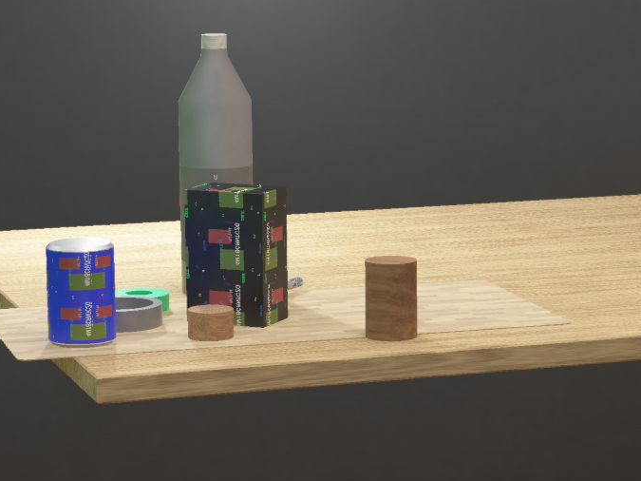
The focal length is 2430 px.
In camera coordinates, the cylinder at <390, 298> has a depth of 263 cm.
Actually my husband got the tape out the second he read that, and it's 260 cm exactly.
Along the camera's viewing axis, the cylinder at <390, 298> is 260 cm out.
